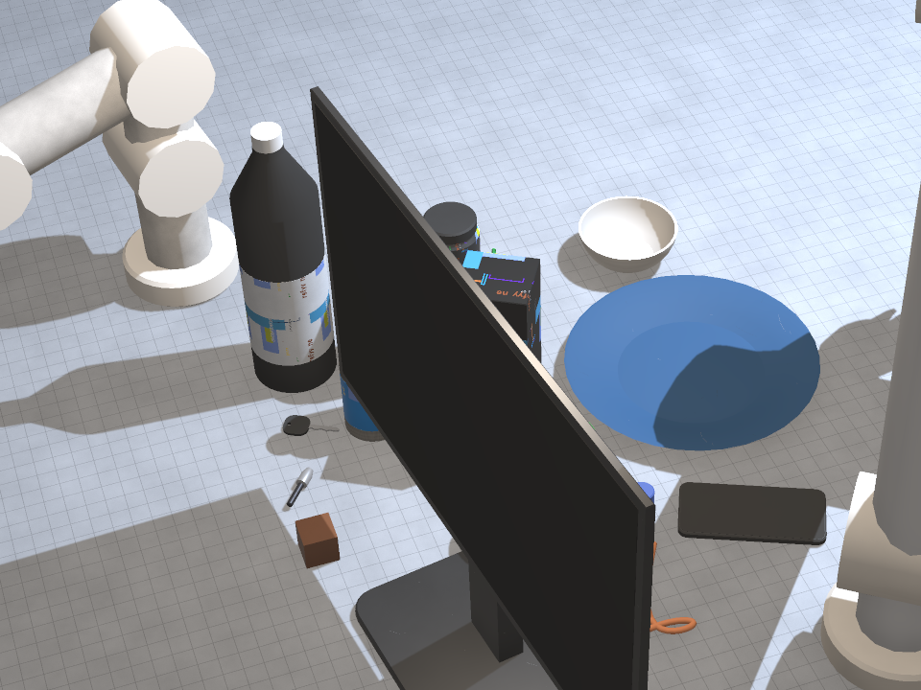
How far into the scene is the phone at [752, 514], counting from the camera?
around 1.97 m
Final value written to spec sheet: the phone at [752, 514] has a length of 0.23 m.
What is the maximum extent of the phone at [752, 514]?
0.23 m
